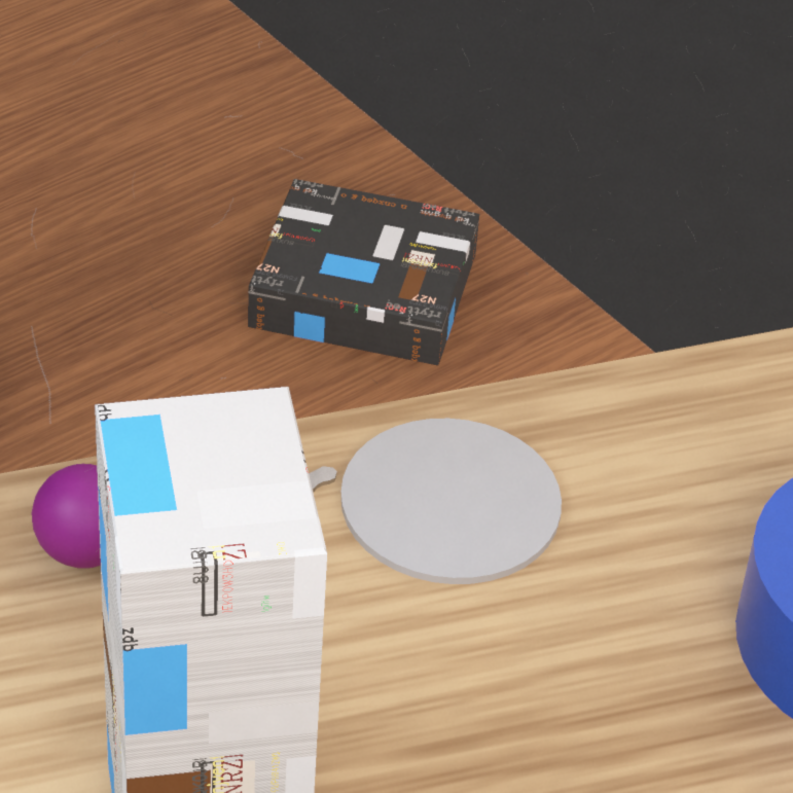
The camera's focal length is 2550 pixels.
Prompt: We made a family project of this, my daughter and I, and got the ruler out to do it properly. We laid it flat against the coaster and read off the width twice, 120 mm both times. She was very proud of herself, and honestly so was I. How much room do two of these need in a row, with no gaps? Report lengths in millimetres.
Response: 240

